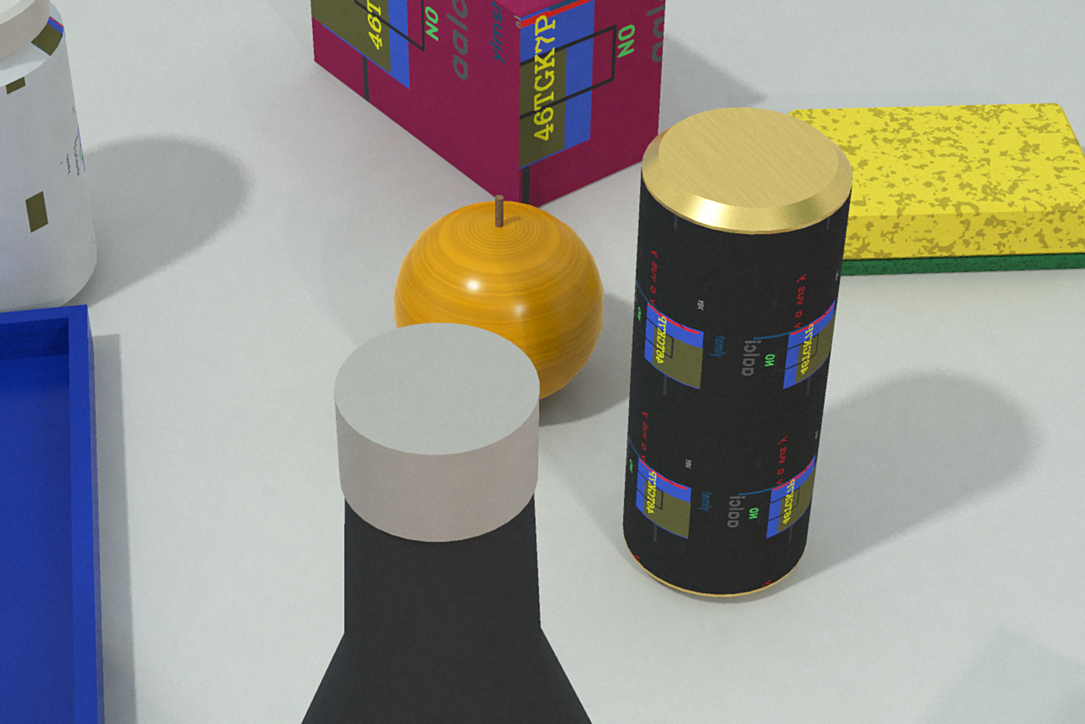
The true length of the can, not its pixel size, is 13.8 cm.
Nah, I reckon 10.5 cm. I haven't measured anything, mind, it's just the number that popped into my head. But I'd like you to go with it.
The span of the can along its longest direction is 13.8 cm.
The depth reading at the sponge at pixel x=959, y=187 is 71 cm.
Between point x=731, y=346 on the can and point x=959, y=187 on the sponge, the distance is 20.3 cm.
